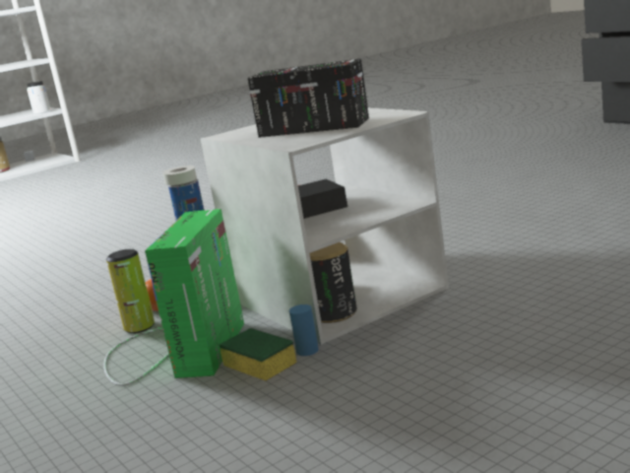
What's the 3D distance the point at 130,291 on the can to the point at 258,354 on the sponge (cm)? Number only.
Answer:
31.3
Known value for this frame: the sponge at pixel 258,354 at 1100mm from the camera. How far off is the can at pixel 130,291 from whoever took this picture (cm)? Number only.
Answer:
131
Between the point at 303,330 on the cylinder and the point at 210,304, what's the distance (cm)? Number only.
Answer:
14
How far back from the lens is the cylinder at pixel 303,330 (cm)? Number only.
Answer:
114
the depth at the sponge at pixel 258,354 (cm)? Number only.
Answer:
110
